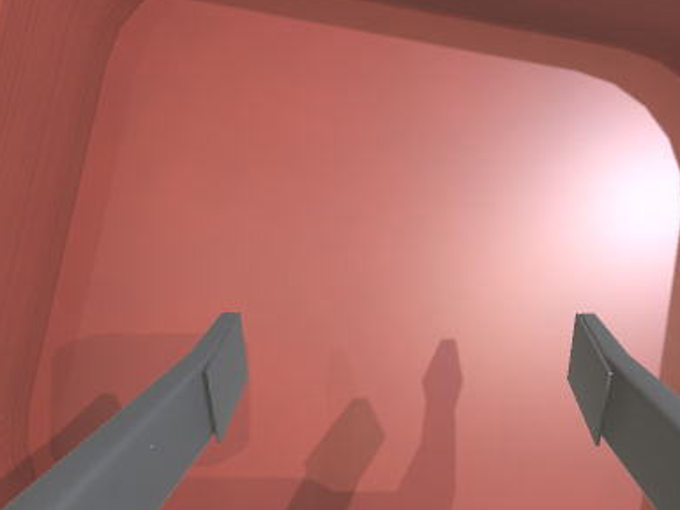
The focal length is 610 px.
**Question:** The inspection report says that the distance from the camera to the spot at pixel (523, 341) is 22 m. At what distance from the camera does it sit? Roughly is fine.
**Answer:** That 22 m doesn't fit this picture. I'd estimate 22 cm.

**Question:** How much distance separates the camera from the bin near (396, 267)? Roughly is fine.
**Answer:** 22 cm

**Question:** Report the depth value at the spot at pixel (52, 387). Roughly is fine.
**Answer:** 22 cm

